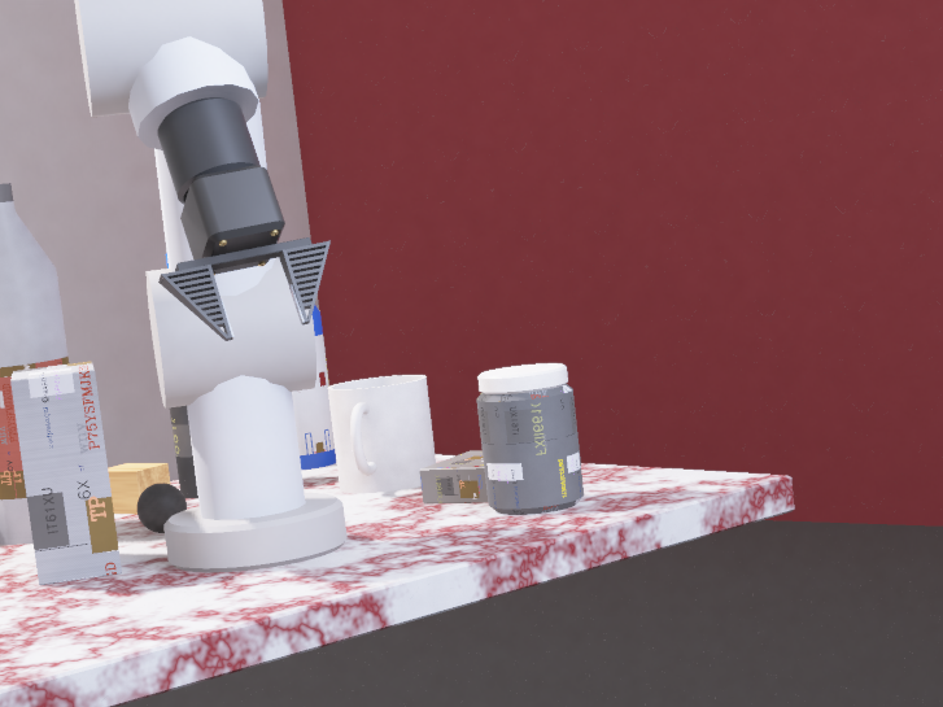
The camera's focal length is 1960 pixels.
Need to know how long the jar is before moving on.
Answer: about 0.12 metres
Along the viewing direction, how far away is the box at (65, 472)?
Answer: about 1.49 metres
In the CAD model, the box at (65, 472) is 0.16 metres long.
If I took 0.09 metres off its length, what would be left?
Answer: 0.07 metres
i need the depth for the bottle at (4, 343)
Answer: about 1.64 metres
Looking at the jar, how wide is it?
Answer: about 0.07 metres
